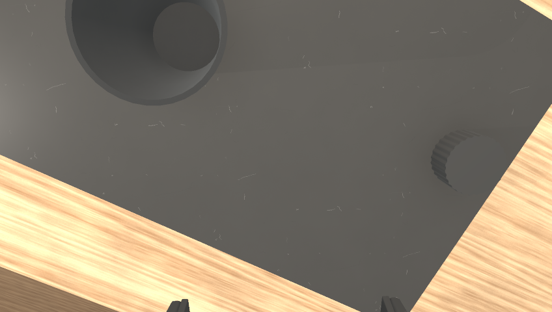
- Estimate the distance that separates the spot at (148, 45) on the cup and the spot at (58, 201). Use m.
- ~0.149 meters
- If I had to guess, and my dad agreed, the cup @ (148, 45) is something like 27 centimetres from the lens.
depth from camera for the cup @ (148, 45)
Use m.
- ~0.259 meters
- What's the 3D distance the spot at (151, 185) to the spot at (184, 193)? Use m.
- ~0.027 meters
